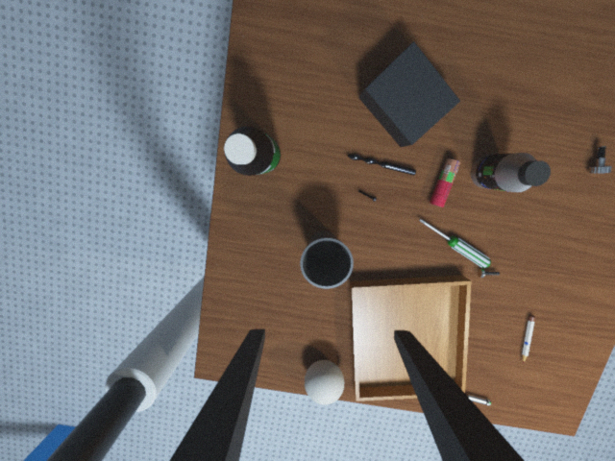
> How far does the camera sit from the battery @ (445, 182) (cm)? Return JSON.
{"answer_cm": 44.4}
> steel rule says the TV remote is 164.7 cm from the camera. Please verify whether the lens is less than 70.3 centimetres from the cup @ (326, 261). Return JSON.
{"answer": true}
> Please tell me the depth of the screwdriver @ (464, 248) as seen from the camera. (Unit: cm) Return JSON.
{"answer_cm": 46.8}
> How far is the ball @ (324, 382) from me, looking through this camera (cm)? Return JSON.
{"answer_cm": 47.3}
